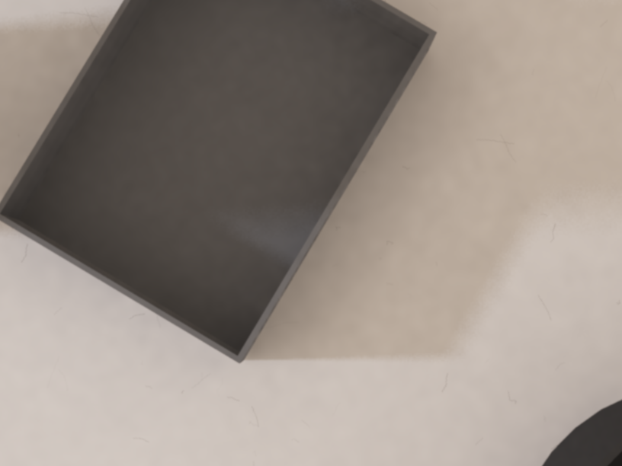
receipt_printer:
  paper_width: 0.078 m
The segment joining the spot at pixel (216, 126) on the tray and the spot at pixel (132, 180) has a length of 0.044 m.
